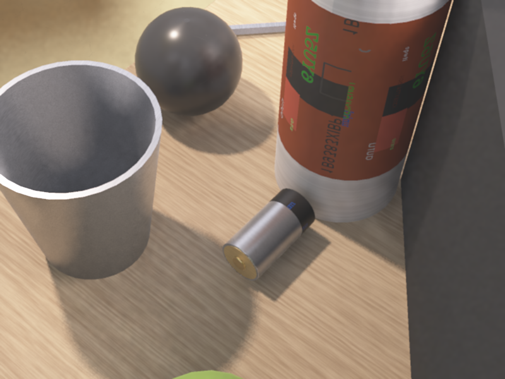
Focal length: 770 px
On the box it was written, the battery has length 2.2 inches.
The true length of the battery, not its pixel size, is 2.2 inches.
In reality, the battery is 1 inch wide.
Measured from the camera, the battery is 16.5 inches away.
